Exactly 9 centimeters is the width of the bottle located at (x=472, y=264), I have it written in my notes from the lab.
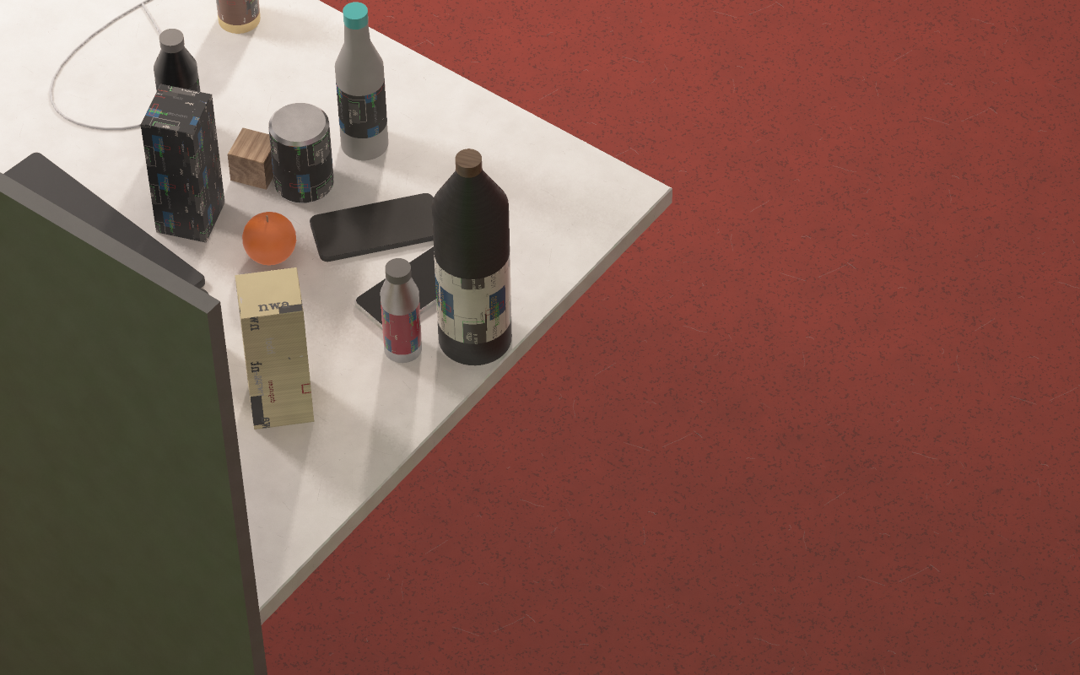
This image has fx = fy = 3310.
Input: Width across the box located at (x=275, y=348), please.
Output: around 7 centimeters
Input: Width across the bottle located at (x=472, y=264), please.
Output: 9 centimeters
